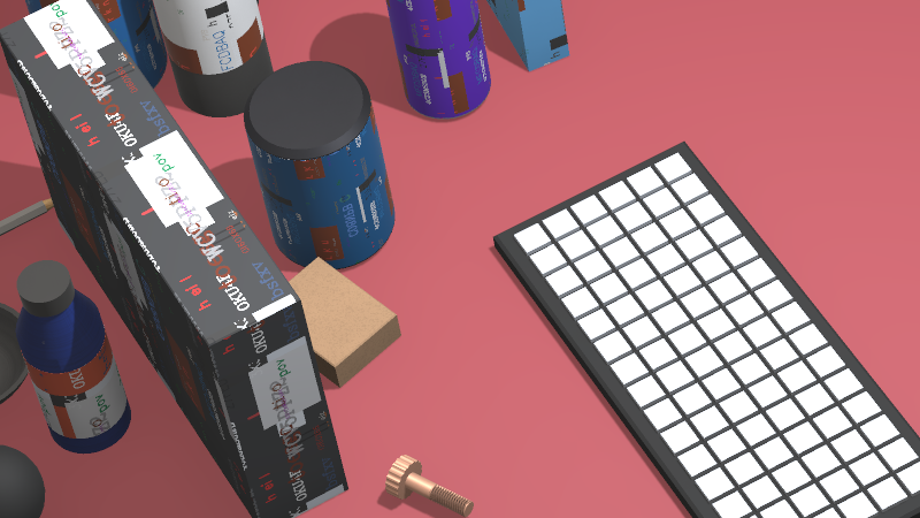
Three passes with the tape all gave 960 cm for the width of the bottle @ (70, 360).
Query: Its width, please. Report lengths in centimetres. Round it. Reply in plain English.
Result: It looks closer to 5 cm, so I'd double-check that 960 cm.
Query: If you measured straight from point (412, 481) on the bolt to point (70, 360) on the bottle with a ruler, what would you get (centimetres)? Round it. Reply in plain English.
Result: Around 20 cm.
